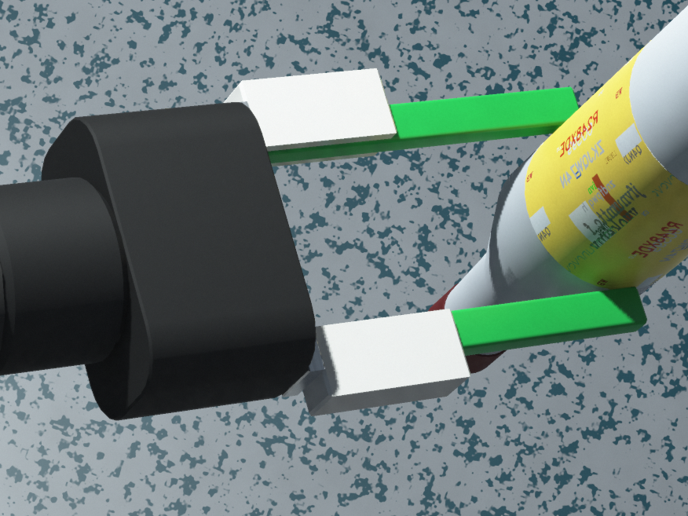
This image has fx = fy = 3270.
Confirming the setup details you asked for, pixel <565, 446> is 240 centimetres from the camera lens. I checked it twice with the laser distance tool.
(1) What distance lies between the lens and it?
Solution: 240 centimetres
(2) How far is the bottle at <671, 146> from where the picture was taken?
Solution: about 100.3 centimetres
